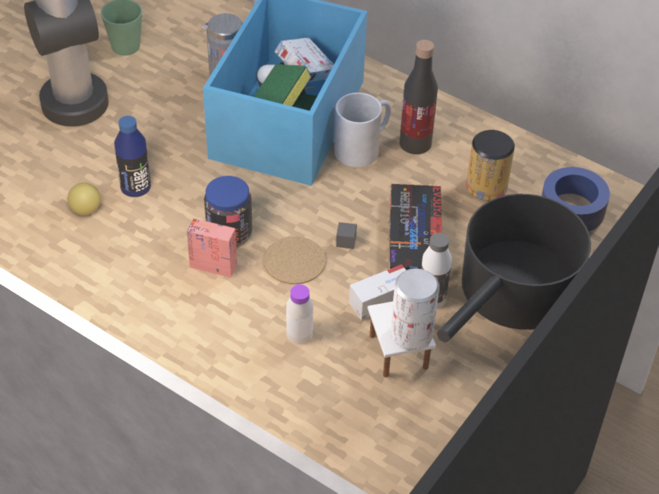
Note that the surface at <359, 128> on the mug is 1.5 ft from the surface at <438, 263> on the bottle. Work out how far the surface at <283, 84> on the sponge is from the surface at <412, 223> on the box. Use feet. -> 1.5 ft
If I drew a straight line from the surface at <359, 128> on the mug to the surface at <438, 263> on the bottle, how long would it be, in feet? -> 1.5 ft
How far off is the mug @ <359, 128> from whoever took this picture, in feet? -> 9.9 ft
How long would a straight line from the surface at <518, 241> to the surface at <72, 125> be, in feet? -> 3.6 ft
